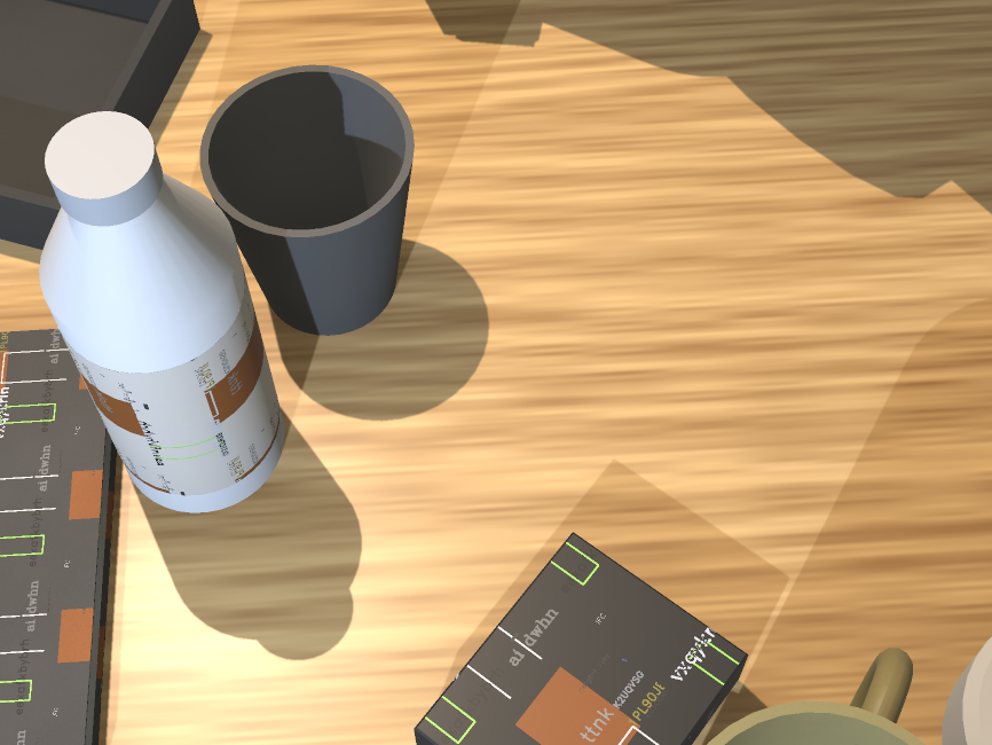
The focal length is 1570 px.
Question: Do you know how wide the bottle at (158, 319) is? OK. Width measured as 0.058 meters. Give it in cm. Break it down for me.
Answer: Actual size = 5.8 cm (your figure)
Answer: 5.8 cm
